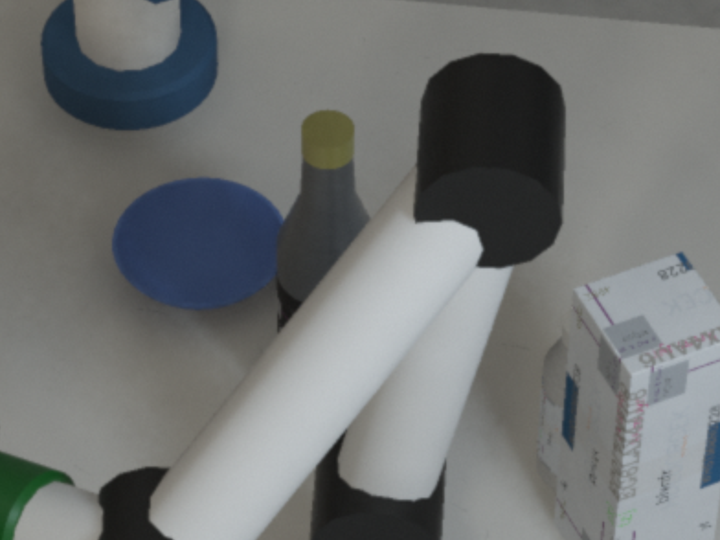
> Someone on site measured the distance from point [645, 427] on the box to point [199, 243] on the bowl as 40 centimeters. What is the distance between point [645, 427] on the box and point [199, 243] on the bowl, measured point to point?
The segment joining point [645, 427] on the box and point [199, 243] on the bowl has a length of 40 centimeters.
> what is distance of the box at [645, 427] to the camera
In camera coordinates, the box at [645, 427] has a depth of 174 centimeters.
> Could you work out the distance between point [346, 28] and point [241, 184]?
The straight-line distance between point [346, 28] and point [241, 184] is 18 centimeters.
